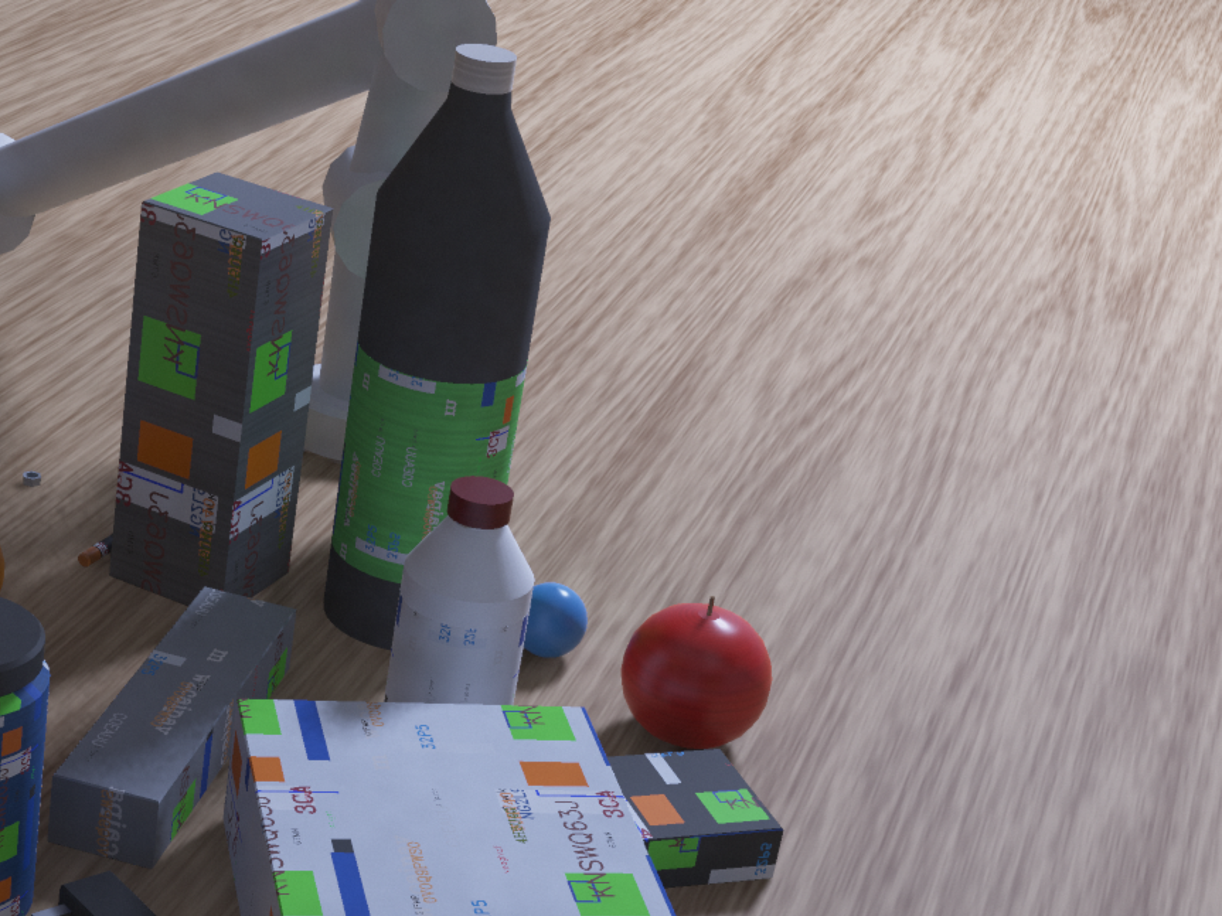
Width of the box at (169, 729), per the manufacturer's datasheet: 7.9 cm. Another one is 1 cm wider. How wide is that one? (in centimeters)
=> 8.9 cm
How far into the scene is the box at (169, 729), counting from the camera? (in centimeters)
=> Approximately 155.8 cm
